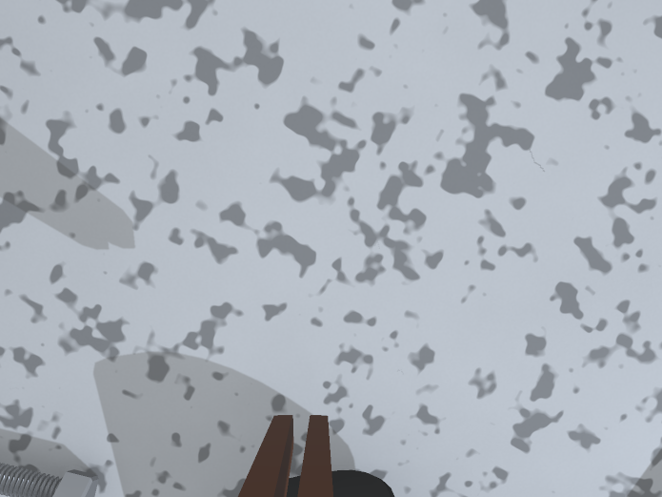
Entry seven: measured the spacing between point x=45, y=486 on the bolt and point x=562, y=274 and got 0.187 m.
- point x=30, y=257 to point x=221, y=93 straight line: 0.083 m
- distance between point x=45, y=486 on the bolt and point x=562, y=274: 0.187 m
